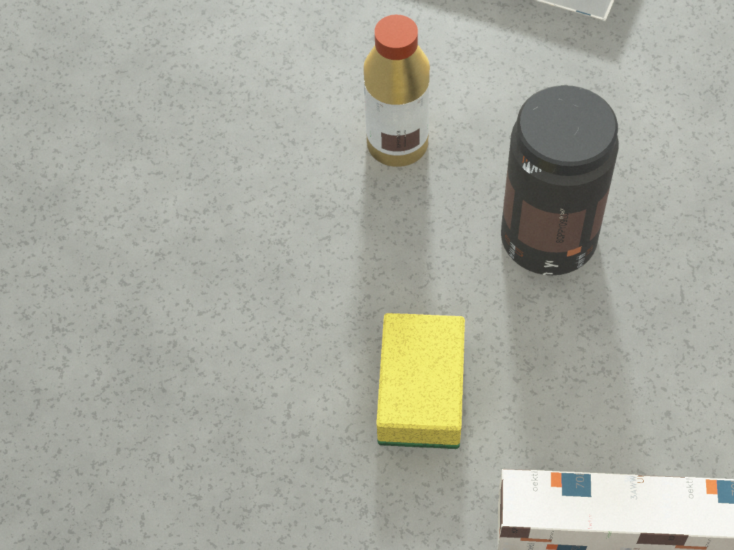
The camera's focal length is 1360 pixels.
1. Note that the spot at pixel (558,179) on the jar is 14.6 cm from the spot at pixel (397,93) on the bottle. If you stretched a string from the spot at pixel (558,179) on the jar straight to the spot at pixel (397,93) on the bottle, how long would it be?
14.6 cm
